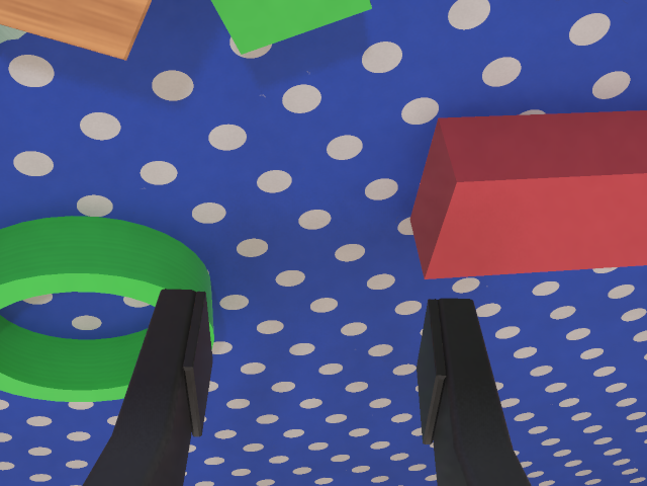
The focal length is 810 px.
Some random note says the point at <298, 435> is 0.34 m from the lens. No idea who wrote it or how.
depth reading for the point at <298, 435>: 0.47 m.
